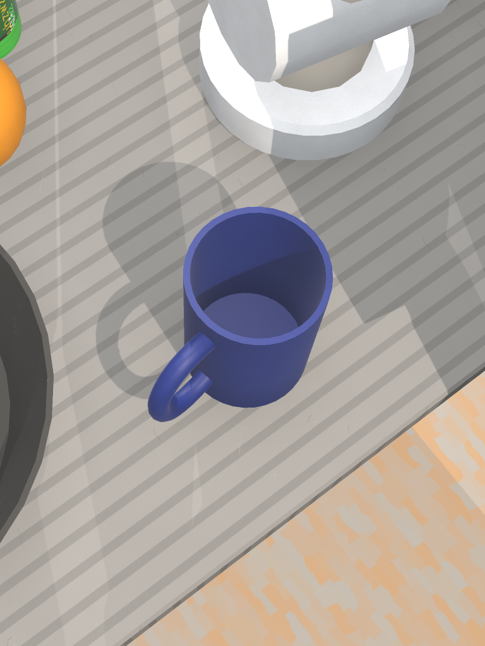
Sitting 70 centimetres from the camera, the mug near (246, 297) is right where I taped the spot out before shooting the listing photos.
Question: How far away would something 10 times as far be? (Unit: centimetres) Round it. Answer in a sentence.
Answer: That would be 700 centimetres.

